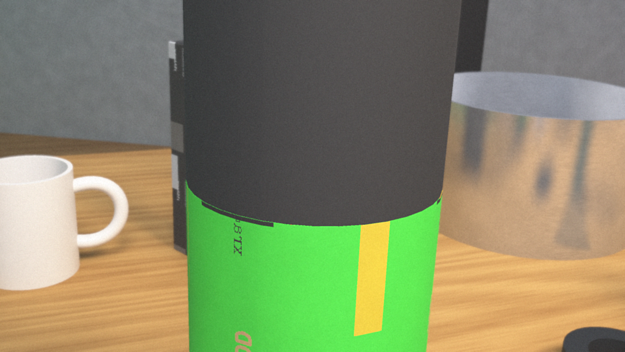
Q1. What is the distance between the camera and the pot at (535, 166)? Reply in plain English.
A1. Close to 53.8 cm.

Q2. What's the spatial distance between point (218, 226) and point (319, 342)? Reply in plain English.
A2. 4.7 cm or so.

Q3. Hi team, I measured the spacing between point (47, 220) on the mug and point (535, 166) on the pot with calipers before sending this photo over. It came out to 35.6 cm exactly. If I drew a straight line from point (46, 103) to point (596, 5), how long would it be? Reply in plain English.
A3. I get 256.6 cm.

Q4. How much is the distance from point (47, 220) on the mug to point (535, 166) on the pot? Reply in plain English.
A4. It comes to 35.6 cm.

